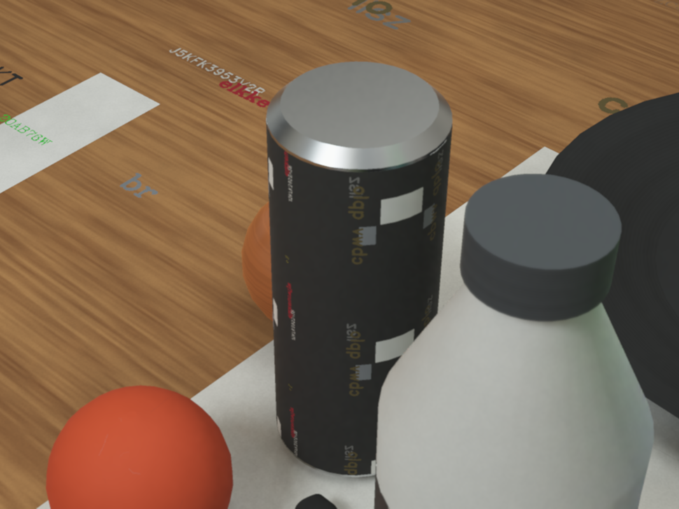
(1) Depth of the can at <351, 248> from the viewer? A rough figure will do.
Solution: 14 inches
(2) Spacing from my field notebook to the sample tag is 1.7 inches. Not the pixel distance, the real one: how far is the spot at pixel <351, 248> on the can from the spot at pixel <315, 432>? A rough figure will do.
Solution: 3 inches
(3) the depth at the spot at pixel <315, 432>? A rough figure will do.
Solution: 16 inches
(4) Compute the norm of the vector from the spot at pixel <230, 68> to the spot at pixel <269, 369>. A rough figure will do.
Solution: 9 inches
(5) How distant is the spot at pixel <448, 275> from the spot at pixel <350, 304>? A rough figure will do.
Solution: 6 inches
